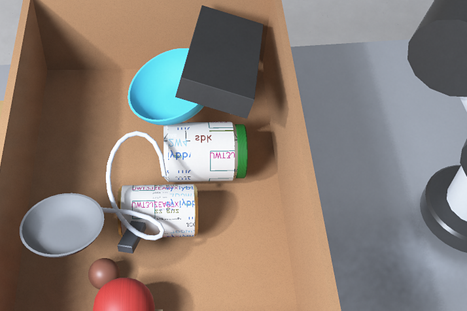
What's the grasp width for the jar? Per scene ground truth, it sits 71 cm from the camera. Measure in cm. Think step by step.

Distance from the camera: about 71.0 cm (as stated)
Endpoints: (164, 152), (247, 151)
Size in the image = sqrt((247 - 164)^2 + (152 - 151)^2) = 83 px
Focal length: about 660 px
Actual size = distance from the camera * size in the image / focal length = 71.0 * 83 / 660 = 8.9 cm
